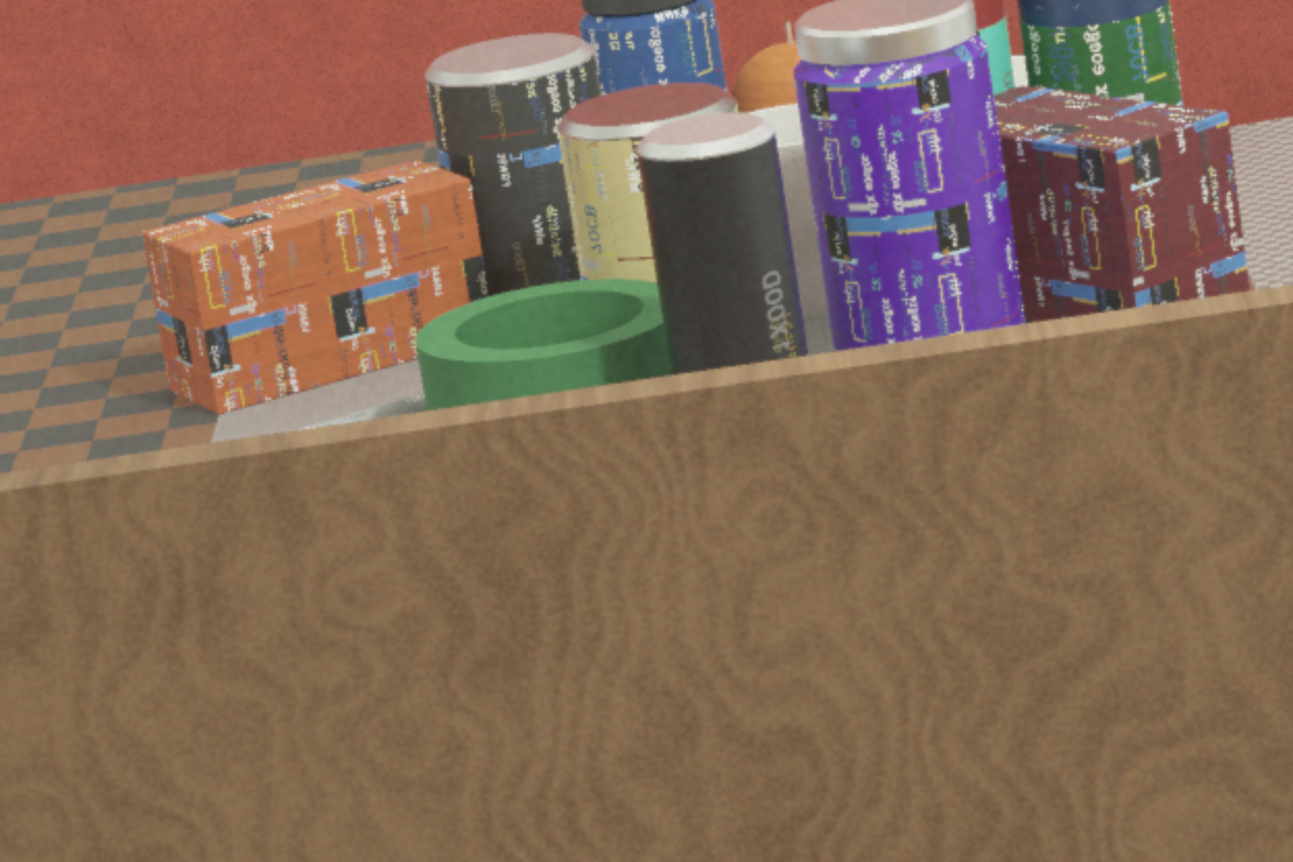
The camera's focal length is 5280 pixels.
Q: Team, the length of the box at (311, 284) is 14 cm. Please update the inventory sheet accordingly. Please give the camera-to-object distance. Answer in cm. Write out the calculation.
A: Real span = 14.0 cm (given)
Edge pixels: (160, 328), (479, 244)
Span in pixels = √((479 − 160)² + (328 − 244)²) = 330 px
Distance = focal length × real span ÷ span in pixels = 5280 × 14.0 ÷ 330 = 224.0 cm
